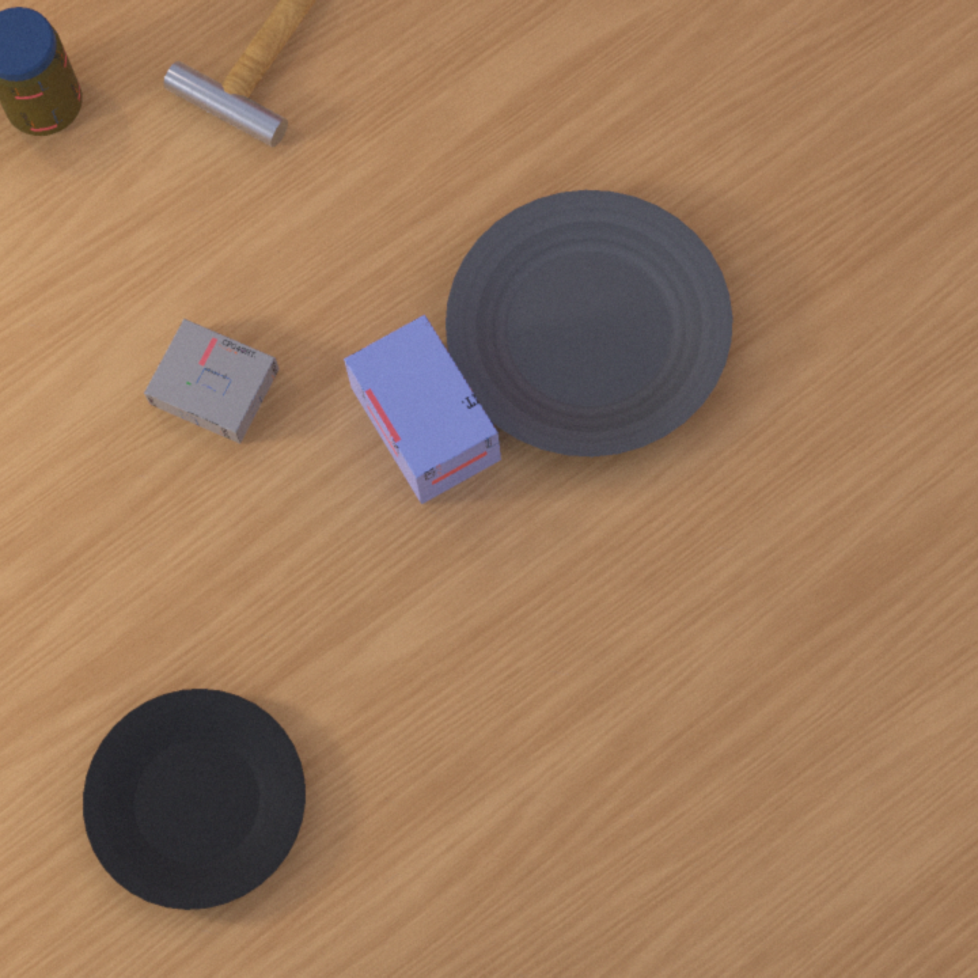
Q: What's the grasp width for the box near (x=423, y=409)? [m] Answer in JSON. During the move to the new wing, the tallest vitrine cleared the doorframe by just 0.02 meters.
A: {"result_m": 0.08}
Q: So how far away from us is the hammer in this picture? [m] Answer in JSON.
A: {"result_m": 2.17}
